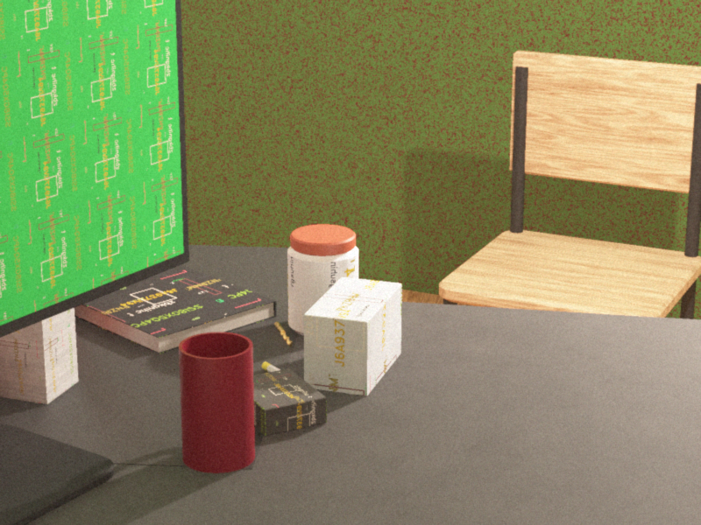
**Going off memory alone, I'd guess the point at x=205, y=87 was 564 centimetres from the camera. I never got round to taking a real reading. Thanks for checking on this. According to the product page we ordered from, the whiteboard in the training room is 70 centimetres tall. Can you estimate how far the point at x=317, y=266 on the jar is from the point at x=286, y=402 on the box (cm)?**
25 centimetres

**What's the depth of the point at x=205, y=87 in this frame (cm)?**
461 centimetres

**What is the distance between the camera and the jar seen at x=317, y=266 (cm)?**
178 centimetres

